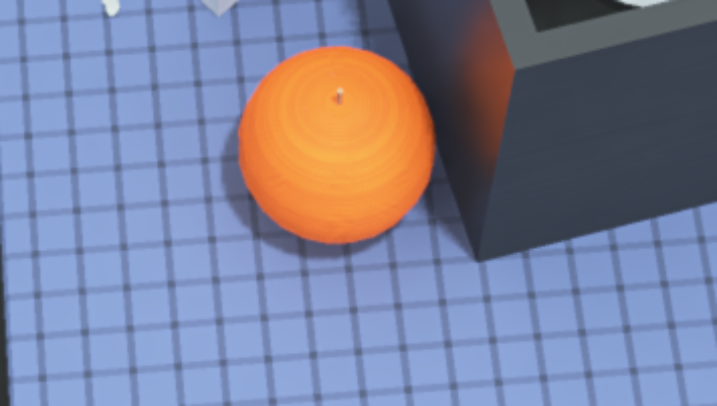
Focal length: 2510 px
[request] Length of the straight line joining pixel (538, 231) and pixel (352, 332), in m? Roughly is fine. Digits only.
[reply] 0.09
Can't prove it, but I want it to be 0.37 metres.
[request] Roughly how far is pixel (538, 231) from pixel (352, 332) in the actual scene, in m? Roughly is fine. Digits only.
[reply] 0.09
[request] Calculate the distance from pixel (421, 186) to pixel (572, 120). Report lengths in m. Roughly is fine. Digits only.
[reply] 0.09
